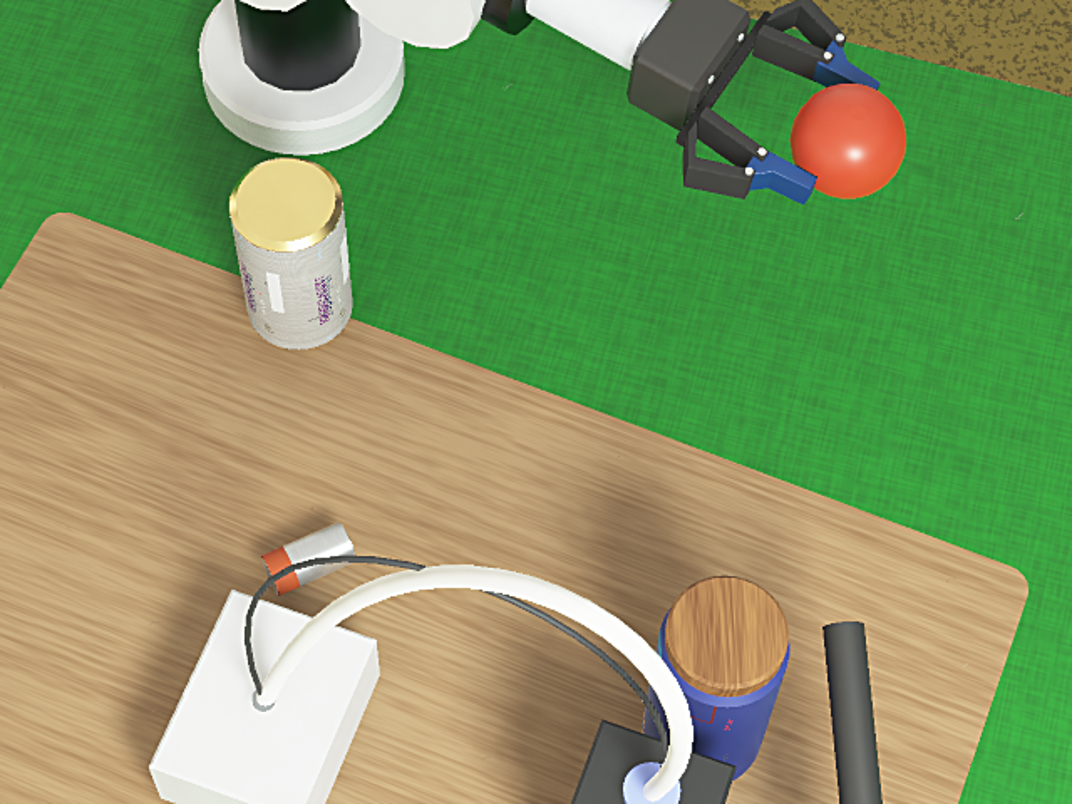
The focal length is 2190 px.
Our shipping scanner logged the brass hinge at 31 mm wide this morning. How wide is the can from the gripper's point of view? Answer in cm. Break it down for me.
Depth ≈ 129.6 cm
Opposite edges: (238, 259), (346, 248)
Span in the image = √((346 - 238)² + (259 - 248)²) = 109 px
Physical span = depth · span in the image / focal length = 129.6 · 109 / 2190 = 6.5 cm
